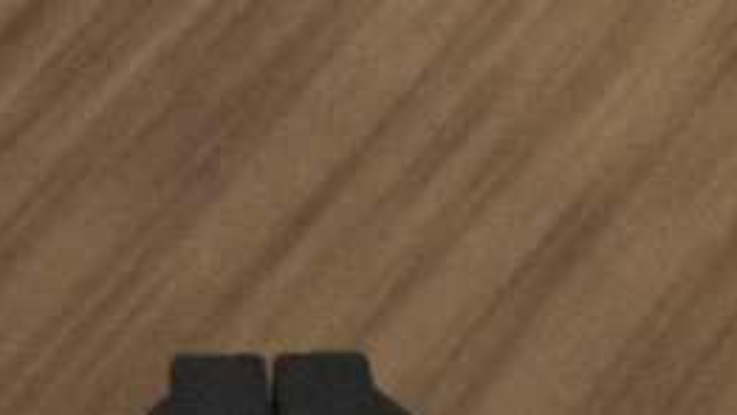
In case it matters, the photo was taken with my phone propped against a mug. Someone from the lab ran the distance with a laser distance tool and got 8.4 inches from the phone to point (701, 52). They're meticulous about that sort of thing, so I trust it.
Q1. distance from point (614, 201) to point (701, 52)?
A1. Straight line: 1.3 inches.

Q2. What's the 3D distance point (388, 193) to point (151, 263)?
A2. Straight line: 1.7 inches.

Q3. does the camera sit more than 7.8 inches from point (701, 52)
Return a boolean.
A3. True

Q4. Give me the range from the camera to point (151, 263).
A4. That's 7.5 inches.

